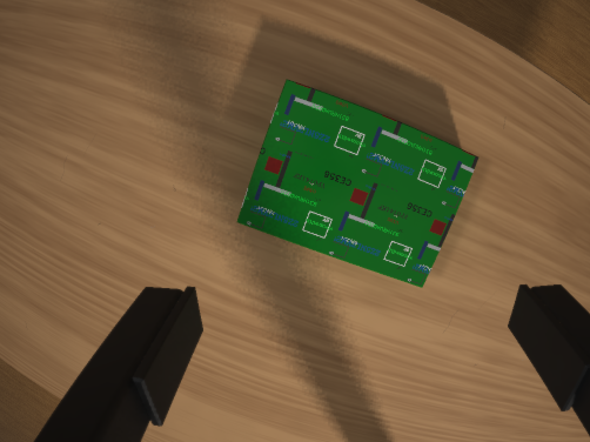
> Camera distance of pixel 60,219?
306 millimetres
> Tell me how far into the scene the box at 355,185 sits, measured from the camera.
245 millimetres
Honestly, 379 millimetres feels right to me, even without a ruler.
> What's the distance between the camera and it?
245 millimetres
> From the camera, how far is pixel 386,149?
238 millimetres
